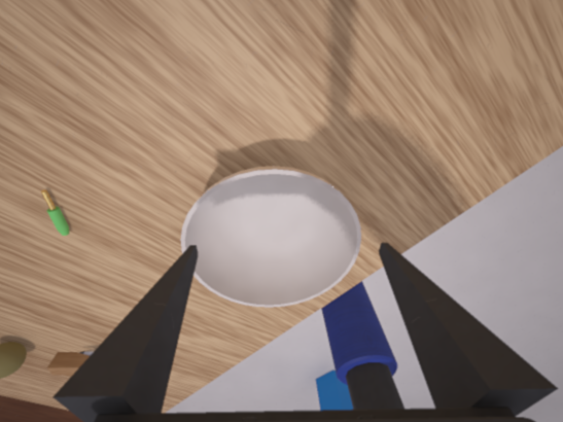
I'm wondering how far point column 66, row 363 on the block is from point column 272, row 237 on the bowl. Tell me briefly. roughly 0.334 meters
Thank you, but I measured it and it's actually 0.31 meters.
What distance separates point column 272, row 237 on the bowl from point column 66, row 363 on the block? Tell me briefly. You said it's 0.31 meters.
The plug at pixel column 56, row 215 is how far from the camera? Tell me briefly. 0.197 meters from the camera.
